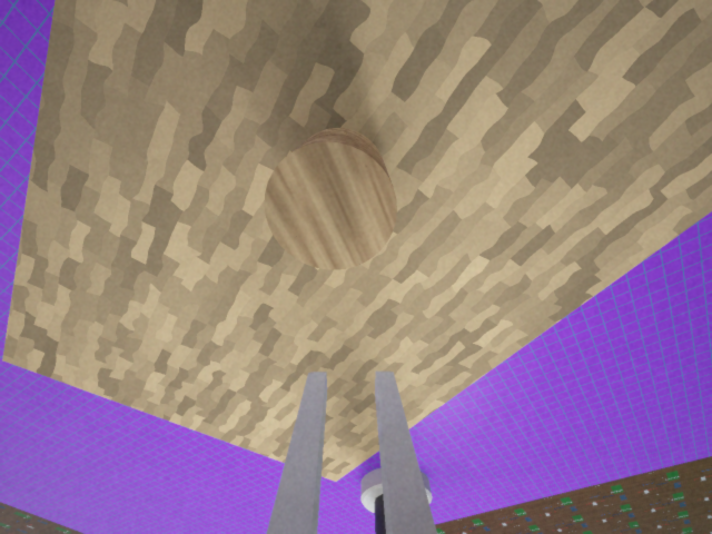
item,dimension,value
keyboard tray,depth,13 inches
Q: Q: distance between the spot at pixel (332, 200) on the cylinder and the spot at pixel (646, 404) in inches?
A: Approximately 15.3 inches.
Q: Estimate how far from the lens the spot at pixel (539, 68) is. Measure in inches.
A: Approximately 6.3 inches.
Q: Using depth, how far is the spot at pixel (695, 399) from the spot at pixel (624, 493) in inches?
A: Approximately 85.2 inches.
